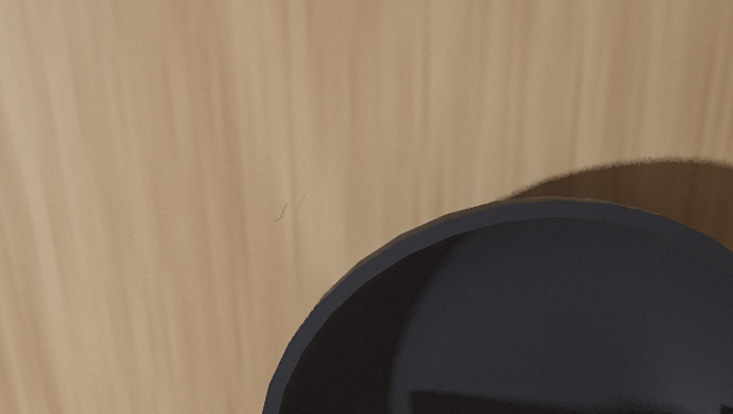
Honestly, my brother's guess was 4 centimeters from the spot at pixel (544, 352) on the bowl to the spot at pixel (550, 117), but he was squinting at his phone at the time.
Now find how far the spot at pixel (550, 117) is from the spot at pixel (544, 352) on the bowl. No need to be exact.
5 centimeters
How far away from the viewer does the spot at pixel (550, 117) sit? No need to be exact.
14 centimeters
